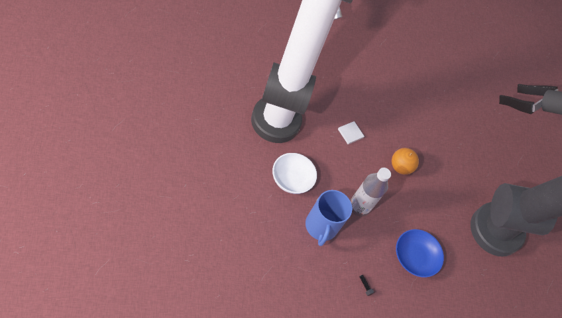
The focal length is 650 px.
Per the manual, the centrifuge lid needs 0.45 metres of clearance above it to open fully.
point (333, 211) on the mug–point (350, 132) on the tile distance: 0.25 metres.
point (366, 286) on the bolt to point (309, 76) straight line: 0.52 metres.
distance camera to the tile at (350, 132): 1.76 metres.
